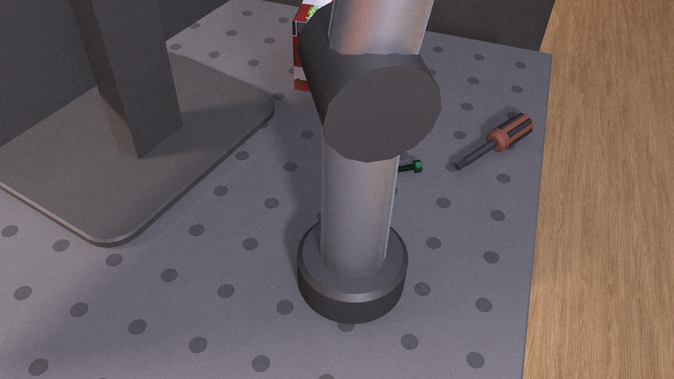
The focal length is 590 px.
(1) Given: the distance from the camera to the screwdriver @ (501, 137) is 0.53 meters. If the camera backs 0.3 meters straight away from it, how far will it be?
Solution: 0.83 meters
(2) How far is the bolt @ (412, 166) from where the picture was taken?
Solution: 0.518 meters
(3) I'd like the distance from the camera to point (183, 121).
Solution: 0.548 meters
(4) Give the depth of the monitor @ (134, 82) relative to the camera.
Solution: 0.471 meters
